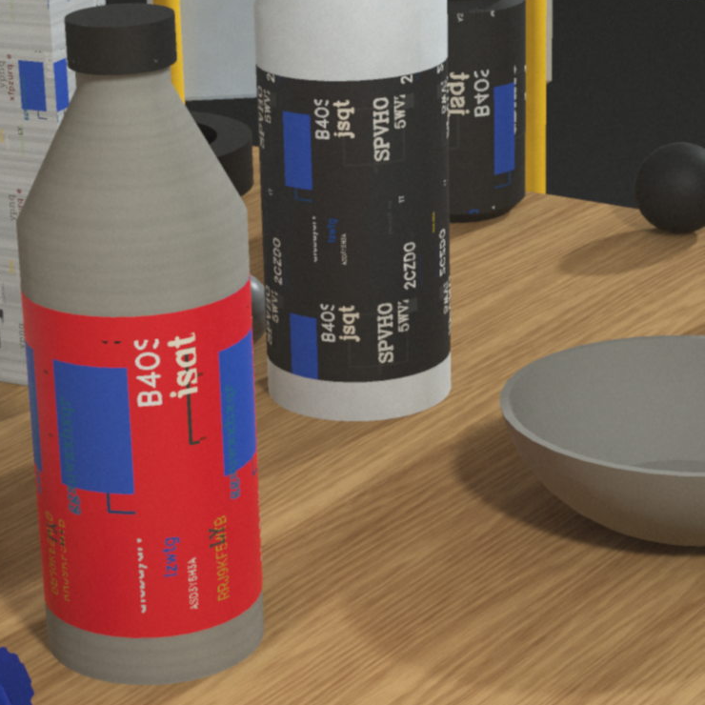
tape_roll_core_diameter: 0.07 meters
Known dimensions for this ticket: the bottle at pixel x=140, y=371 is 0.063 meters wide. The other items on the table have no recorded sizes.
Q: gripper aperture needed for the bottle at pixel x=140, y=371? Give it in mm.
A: 63
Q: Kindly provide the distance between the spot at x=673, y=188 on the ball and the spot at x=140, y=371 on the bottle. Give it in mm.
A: 444
